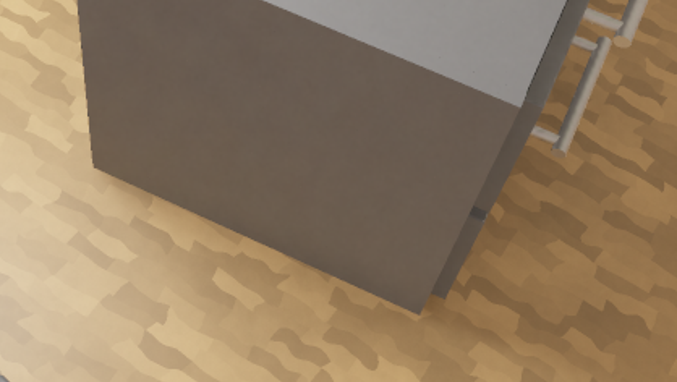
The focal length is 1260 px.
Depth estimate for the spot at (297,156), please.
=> 81.1 cm.
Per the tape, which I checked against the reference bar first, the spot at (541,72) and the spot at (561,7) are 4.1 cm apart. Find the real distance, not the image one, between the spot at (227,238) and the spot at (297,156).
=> 15.9 cm.
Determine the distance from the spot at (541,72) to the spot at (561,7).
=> 4.1 cm.
